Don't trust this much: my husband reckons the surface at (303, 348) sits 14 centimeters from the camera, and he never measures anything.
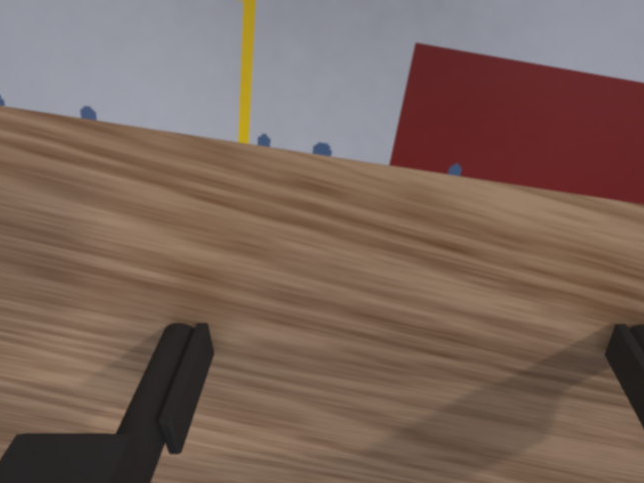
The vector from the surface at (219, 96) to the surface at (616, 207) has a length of 7.2 centimeters.
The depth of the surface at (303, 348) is 11.5 centimeters.
